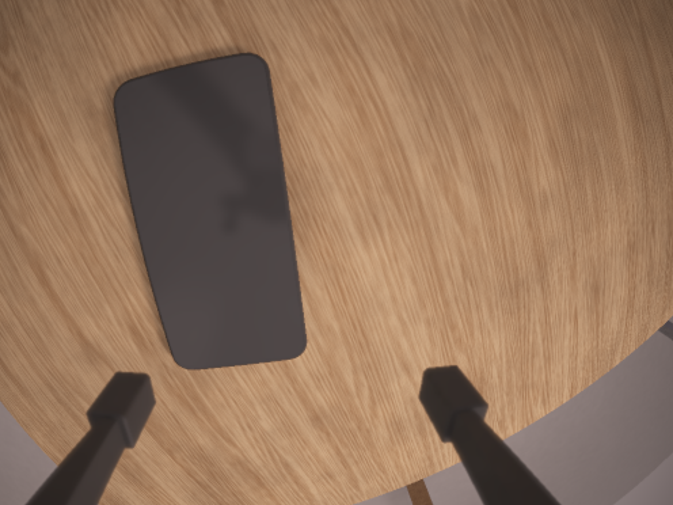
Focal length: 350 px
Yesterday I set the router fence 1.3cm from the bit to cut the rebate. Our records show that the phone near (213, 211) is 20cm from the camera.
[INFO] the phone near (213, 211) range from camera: 20cm.
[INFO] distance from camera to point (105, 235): 20.1cm.
